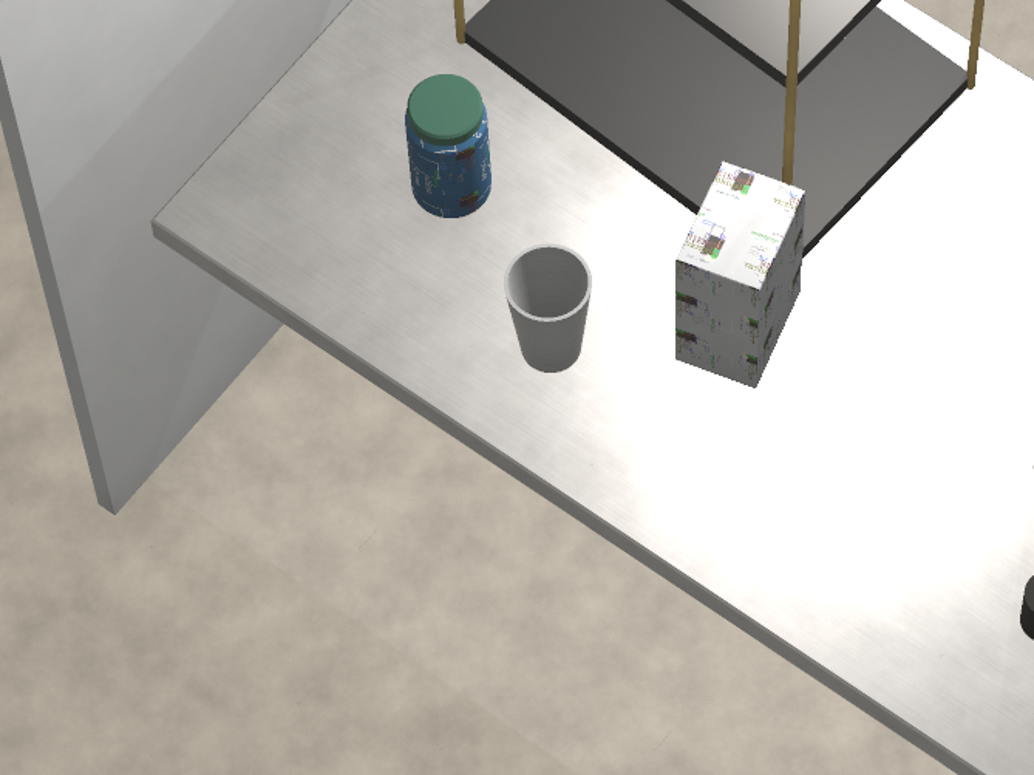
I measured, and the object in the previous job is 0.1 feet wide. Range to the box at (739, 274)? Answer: 11 feet.
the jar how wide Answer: 0.2 feet.
